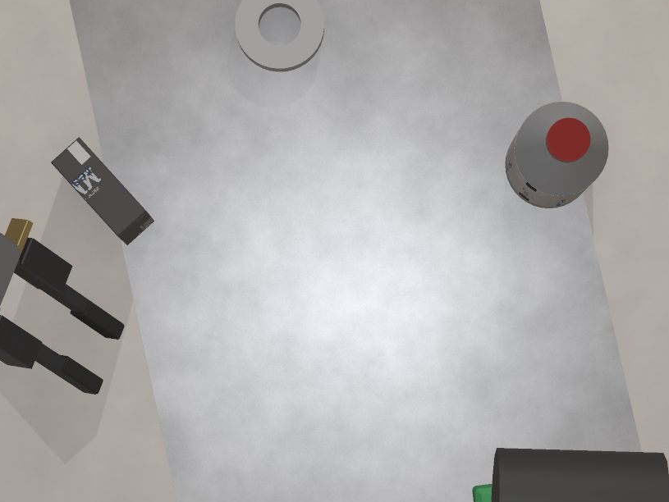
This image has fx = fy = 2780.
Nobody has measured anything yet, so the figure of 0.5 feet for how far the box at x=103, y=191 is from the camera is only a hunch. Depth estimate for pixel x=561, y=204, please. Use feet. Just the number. 6.8
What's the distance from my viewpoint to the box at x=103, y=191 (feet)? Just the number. 6.6
